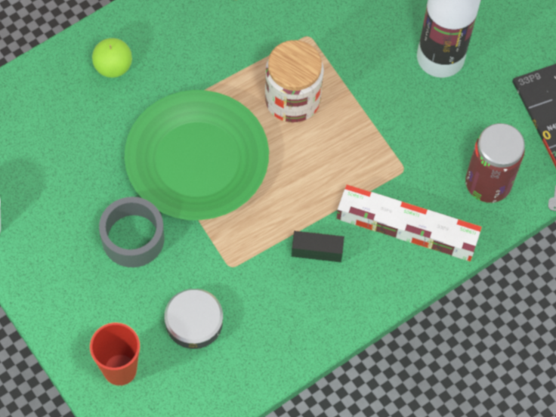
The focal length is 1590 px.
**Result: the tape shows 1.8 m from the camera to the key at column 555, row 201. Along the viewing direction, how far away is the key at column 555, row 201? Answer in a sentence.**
The distance between the lens and the key at column 555, row 201 is 1.8 m.

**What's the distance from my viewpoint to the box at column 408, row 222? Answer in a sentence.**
Seen from the camera, the box at column 408, row 222 lies at a depth of 1.76 m.

